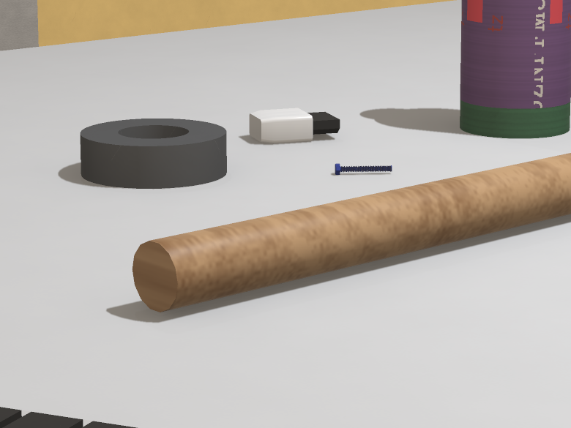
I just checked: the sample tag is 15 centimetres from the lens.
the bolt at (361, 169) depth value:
92.6 centimetres
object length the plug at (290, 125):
4.4 centimetres
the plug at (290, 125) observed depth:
99.3 centimetres
